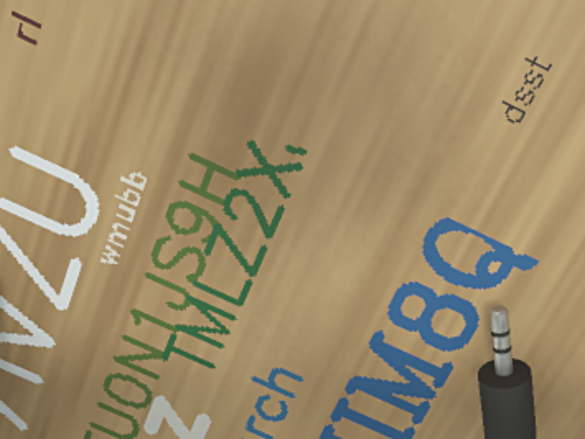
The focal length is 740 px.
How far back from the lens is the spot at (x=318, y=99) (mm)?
The depth is 131 mm.
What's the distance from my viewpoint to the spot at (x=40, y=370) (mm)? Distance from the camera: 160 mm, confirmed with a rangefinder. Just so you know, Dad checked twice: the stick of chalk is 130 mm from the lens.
160 mm, going by the figure you gave.
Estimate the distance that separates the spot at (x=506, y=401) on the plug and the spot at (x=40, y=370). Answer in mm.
93 mm
